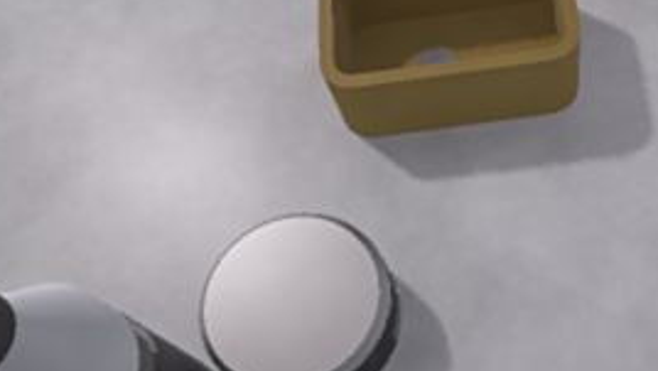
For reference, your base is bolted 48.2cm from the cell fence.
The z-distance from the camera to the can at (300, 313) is 33.2cm.
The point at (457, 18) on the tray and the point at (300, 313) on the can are 19.1cm apart.
